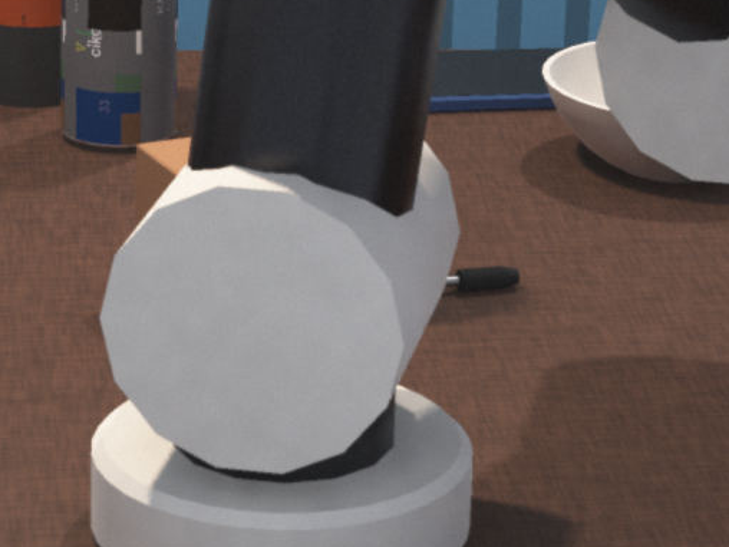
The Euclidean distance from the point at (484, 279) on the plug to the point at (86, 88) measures 24.2 cm.
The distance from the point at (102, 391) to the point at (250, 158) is 21.7 cm.
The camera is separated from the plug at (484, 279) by 130.9 cm.
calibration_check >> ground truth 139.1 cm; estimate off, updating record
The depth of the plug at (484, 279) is 139.1 cm.
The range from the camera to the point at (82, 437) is 124 cm.
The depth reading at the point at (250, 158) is 107.9 cm.
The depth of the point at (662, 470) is 122.6 cm.
